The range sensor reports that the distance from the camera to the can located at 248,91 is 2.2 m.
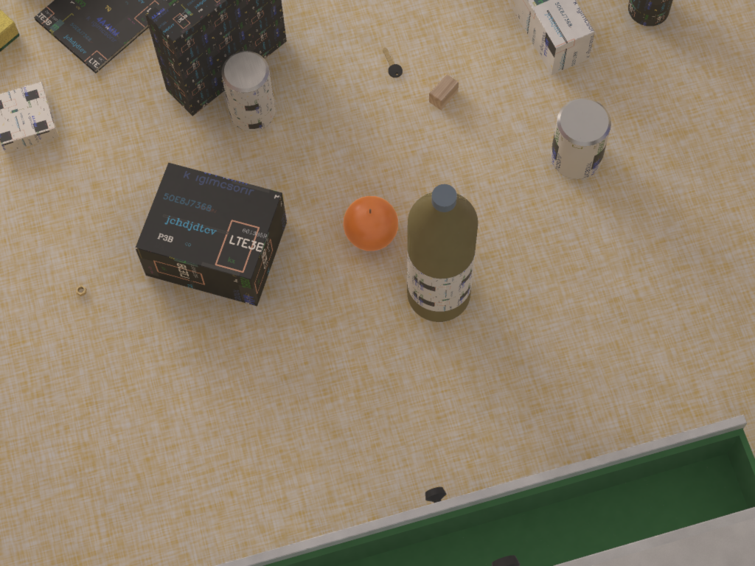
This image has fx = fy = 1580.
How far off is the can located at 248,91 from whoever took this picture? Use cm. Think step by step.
Depth = 220.0 cm (as stated)
No estimate is needed, so the answer is 220.0 cm.
